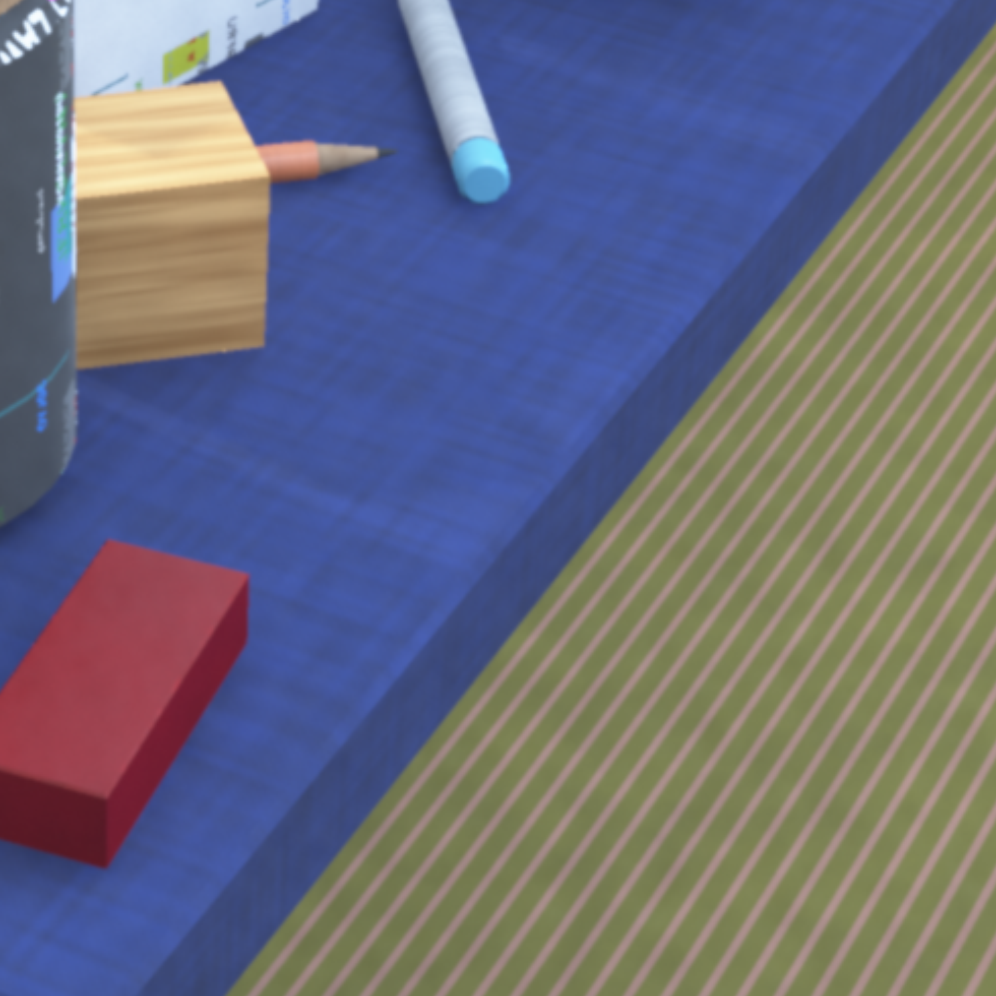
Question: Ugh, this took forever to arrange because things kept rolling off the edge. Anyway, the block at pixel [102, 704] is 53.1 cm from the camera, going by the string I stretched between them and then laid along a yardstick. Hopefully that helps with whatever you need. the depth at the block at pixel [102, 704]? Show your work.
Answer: Distance: about 53.1 cm, as given
Answer: 53.1 cm
